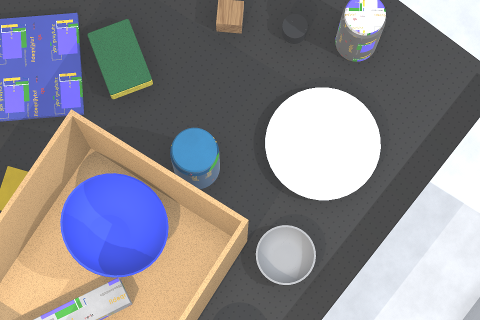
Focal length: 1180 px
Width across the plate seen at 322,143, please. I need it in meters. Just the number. 0.18
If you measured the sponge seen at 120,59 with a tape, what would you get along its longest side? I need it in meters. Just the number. 0.11
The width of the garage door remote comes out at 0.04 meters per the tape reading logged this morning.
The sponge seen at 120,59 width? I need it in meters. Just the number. 0.07
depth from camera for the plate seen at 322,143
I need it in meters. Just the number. 1.9
